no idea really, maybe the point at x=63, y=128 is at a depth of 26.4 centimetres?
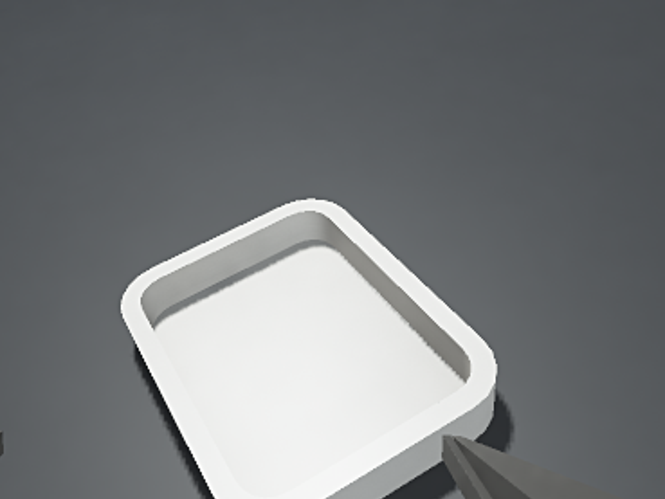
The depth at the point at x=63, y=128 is 42.4 centimetres.
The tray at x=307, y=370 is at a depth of 25.8 centimetres.
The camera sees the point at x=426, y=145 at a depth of 36.1 centimetres.
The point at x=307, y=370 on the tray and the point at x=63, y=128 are 26.1 centimetres apart.
